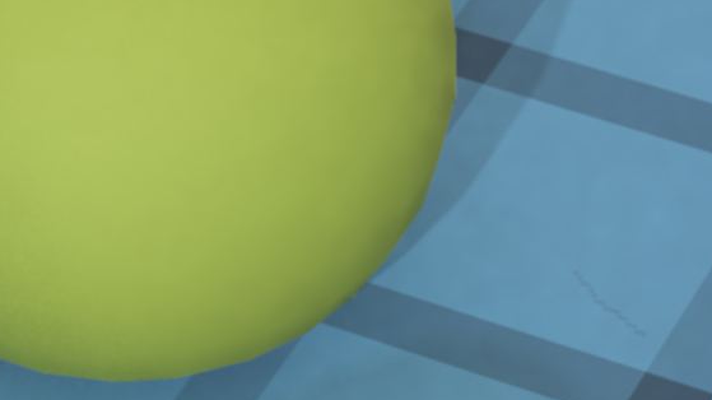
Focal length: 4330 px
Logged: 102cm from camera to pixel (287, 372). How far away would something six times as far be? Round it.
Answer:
That would be 612cm.
